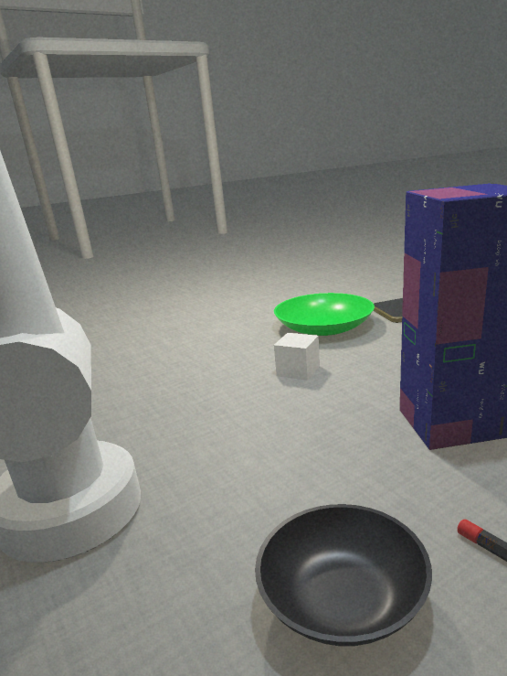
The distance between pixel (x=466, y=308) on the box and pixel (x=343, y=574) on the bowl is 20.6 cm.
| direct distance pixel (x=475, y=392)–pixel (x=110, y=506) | 28.8 cm |
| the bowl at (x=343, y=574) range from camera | 29.4 cm |
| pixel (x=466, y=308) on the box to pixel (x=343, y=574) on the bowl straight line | 20.6 cm |
